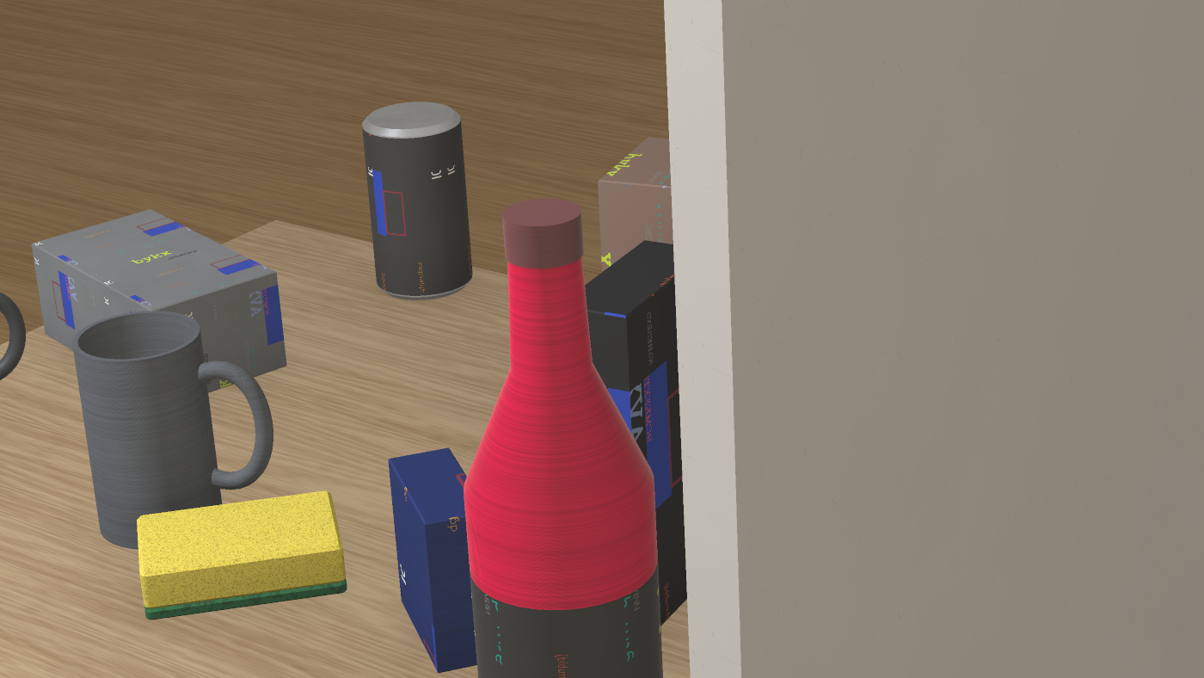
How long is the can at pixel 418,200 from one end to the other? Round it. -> 13 centimetres
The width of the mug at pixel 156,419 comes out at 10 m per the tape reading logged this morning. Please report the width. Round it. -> Roughly 10 centimetres. The 10 m figure must have the wrong number or unit.
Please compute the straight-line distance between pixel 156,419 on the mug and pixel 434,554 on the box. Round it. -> 21 centimetres
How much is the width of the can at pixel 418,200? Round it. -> 7 centimetres
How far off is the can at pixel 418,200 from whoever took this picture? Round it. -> 159 centimetres
